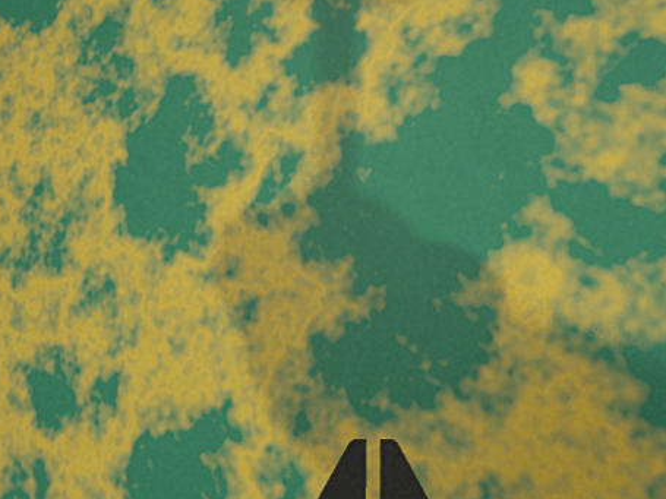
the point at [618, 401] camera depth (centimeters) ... 18
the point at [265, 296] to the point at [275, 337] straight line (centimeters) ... 2
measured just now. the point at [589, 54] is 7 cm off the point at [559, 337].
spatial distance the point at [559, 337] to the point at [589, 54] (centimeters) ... 7
